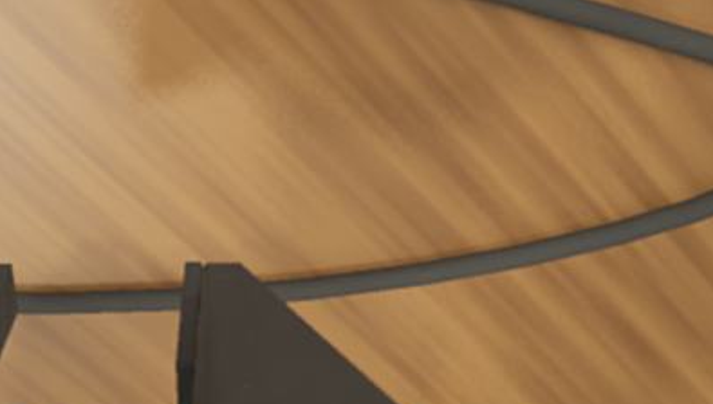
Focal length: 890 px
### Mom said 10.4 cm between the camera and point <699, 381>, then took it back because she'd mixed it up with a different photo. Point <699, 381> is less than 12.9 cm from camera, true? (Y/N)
N

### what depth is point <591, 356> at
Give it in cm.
~20 cm

